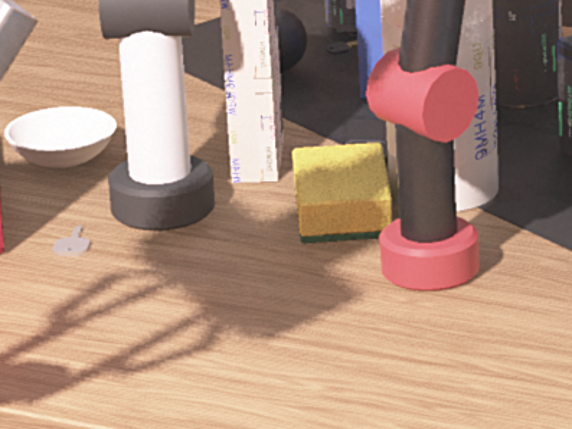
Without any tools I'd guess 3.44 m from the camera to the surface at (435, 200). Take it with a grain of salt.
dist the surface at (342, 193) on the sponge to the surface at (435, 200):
0.13 m
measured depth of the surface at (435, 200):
2.67 m
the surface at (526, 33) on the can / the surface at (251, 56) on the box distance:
0.26 m
